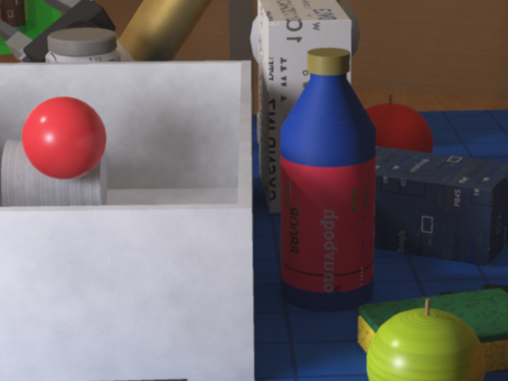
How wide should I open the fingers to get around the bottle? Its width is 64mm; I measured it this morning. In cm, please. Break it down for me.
True span ≈ 6.4 cm, as given
So the width is 6.4 cm.
